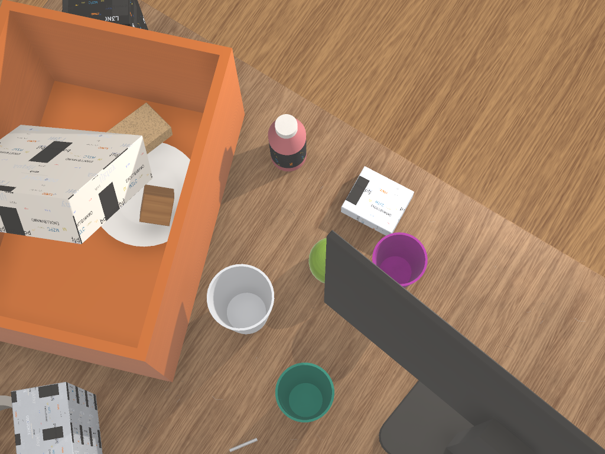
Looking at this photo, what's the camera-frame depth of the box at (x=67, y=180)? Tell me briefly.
Close to 43.9 inches.
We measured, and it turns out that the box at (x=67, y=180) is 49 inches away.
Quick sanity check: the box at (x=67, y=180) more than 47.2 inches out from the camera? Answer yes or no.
yes
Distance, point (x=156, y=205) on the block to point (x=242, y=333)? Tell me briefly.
It comes to 9.3 inches.
